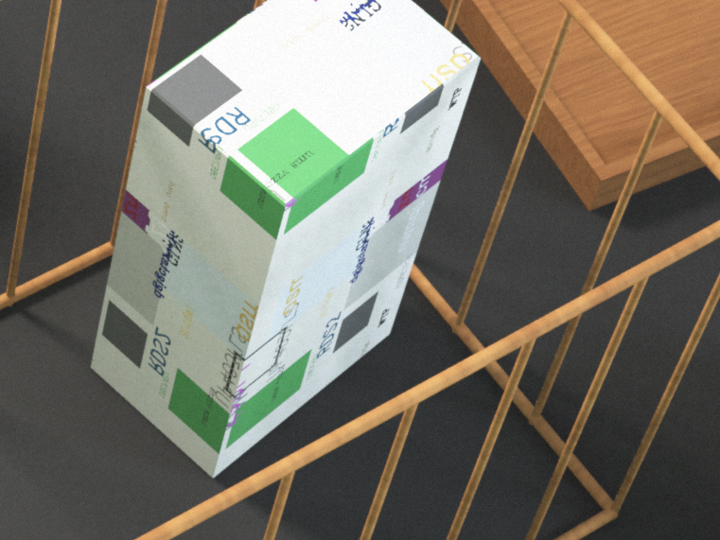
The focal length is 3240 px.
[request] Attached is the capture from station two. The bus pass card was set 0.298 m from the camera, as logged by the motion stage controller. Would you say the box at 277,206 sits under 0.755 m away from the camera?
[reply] No
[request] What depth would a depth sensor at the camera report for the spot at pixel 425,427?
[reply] 1.166 m
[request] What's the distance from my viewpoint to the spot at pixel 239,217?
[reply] 1.028 m
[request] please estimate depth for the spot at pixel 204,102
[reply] 1.024 m
